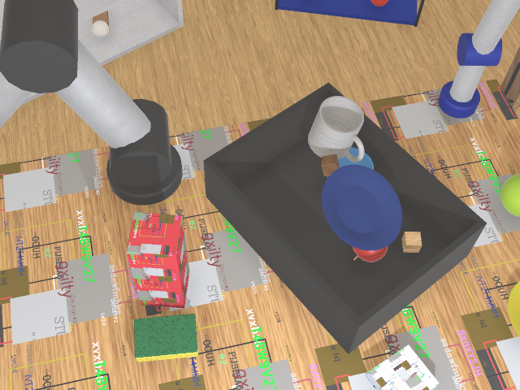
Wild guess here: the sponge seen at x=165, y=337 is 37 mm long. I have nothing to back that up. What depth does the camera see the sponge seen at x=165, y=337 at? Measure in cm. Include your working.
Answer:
True size ≈ 10.1 cm
Endpoints: (134, 340), (196, 335)
Size in pixels = √((196 − 134)² + (340 − 335)²) = 62 px
Focal length ≈ 700 px
Depth = focal length × true size ÷ size in pixels = 700 × 10.1 ÷ 62 = 114.0 cm
